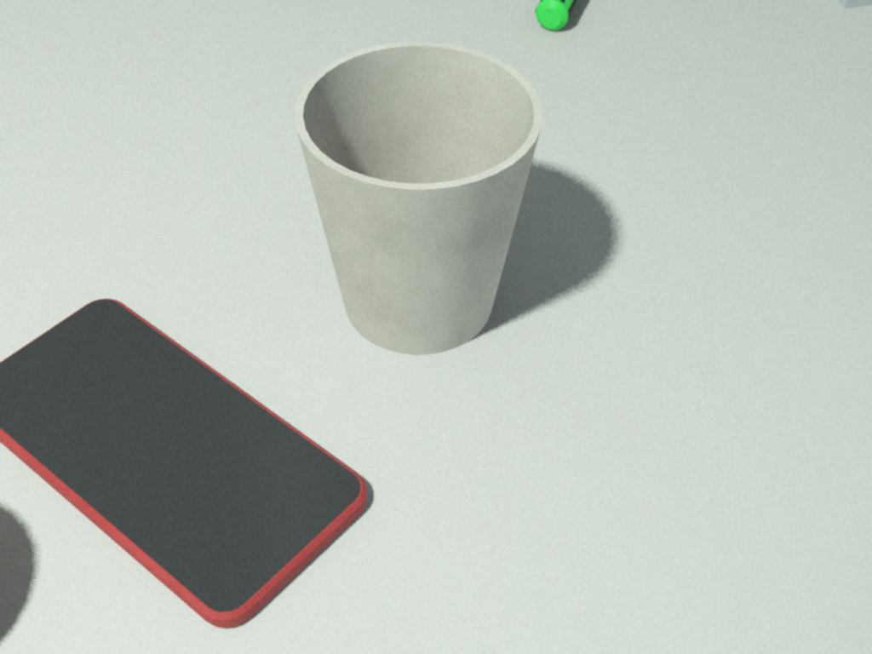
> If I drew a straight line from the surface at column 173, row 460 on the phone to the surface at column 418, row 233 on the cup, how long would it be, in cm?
11.8
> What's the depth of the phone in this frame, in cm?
39.5
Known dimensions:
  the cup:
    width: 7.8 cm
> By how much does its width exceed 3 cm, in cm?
4.8
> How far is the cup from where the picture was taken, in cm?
38.4
